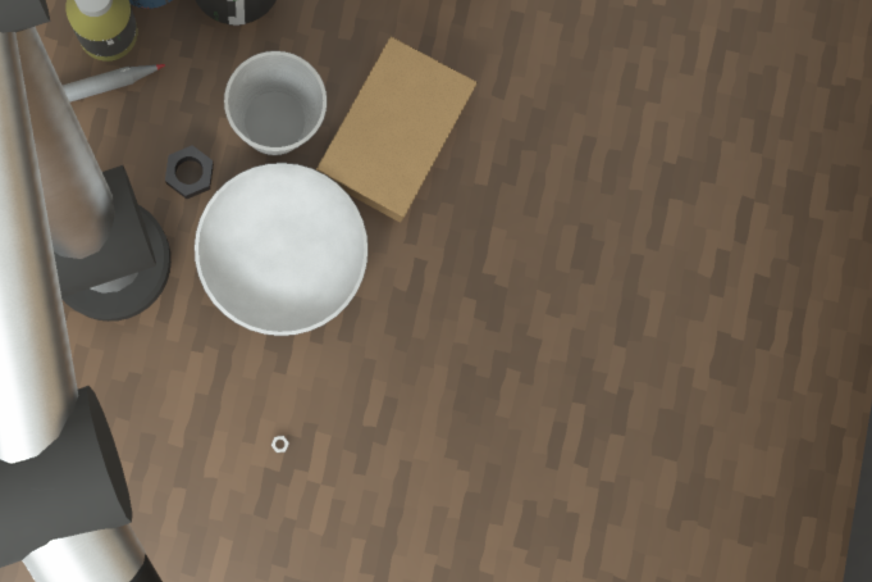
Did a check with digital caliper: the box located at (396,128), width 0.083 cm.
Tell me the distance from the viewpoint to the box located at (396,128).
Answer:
1.165 m
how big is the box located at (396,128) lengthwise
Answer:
0.137 m
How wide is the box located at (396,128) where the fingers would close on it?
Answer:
0.083 cm can't be right. It looks like about 0.083 m.
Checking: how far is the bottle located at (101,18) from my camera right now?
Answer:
1.121 m
